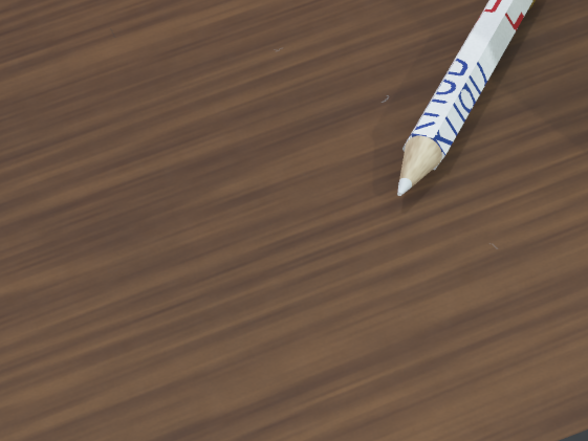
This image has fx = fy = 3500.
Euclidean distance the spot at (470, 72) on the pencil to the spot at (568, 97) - 2.6 cm
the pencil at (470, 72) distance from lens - 84.5 cm
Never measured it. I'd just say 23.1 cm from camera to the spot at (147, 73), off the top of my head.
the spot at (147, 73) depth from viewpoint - 87.1 cm
